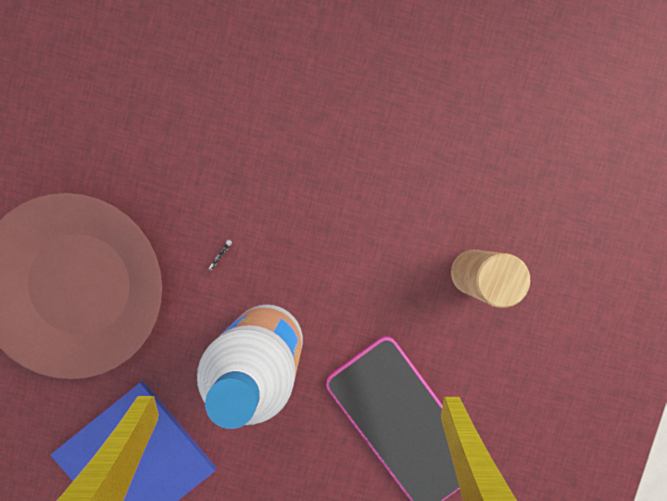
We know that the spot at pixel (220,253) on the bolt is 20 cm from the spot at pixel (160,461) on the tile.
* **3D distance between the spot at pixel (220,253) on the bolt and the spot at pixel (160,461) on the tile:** 20 cm
